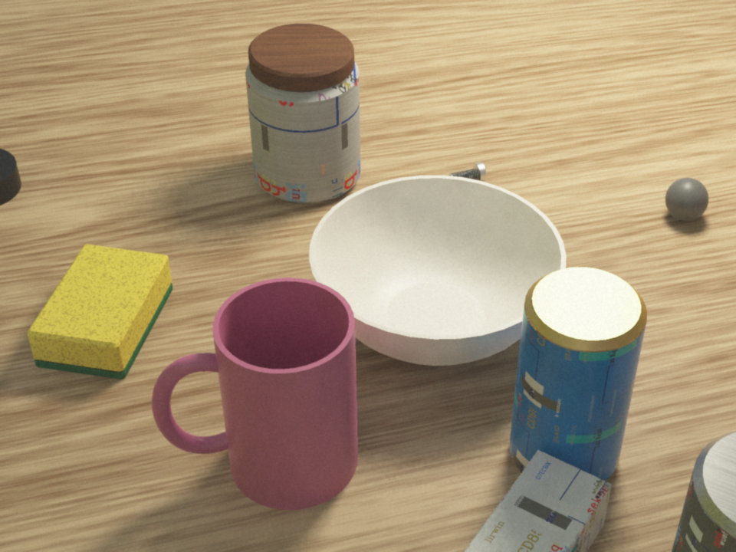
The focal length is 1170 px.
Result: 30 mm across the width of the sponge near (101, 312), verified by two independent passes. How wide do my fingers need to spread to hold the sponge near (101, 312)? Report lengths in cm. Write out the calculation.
Physical span = 3.0 cm, as given
No estimate is needed, so the answer is 3.0 cm.
